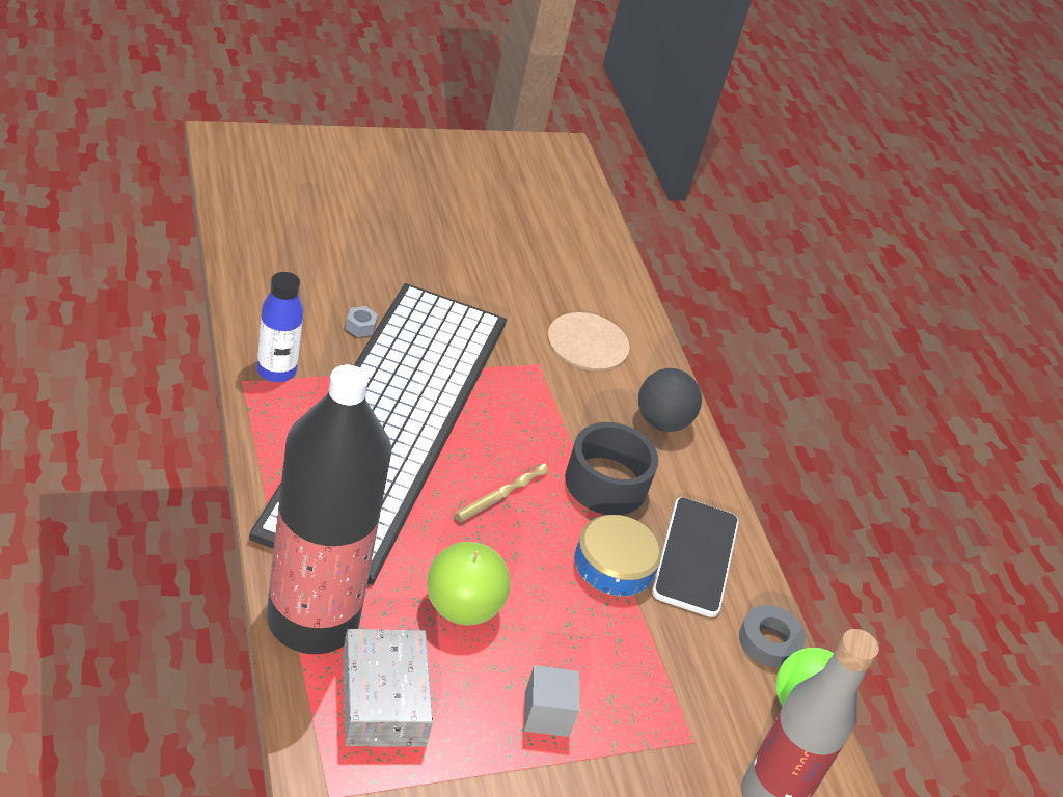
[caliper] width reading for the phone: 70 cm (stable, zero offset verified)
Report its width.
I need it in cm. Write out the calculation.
70 cm can't be right, so I'll go by the picture.
Distance ≈ 149.8 cm
Endpoints: (663, 548), (729, 565)
Size in the image = √((729 − 663)² + (565 − 548)²) = 68 px
Focal length ≈ 1440 px
True size = distance × size in the image ÷ focal length = 149.8 × 68 ÷ 1440 = 7.1 cm
